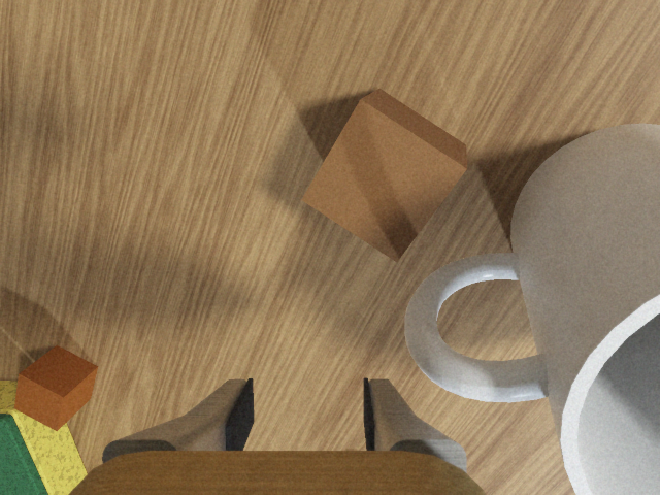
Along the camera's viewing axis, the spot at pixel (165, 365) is 274 millimetres out.
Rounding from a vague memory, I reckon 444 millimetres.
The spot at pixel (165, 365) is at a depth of 274 millimetres.
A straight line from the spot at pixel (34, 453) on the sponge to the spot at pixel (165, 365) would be 99 millimetres long.
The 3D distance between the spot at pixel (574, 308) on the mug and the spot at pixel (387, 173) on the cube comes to 76 millimetres.
